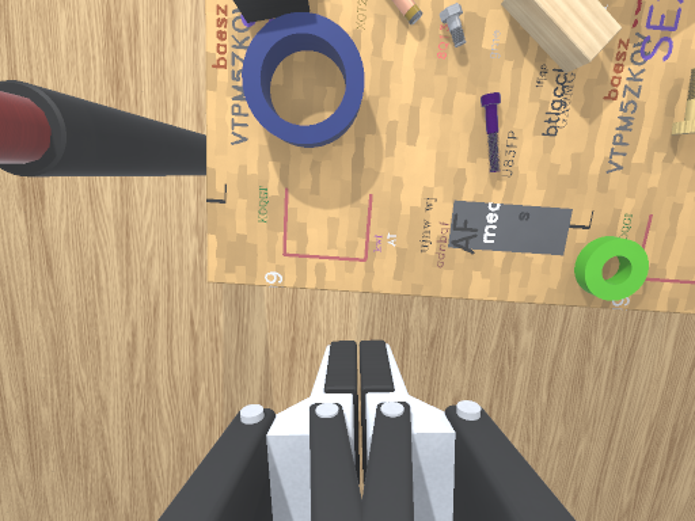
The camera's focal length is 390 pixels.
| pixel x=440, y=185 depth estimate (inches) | 16.1 |
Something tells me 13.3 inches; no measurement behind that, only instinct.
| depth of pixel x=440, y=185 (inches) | 16.1 |
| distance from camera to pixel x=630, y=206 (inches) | 16.4 |
